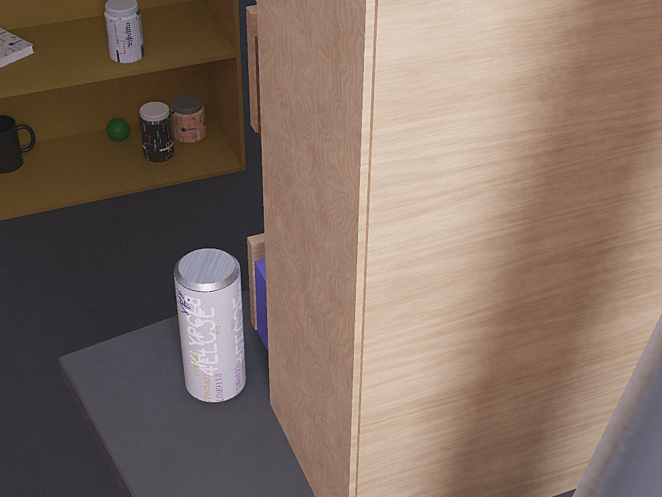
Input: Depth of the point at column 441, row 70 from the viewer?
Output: roughly 22.1 inches
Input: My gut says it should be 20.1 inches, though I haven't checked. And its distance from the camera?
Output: roughly 22.1 inches
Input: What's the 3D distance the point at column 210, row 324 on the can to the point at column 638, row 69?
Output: roughly 16 inches
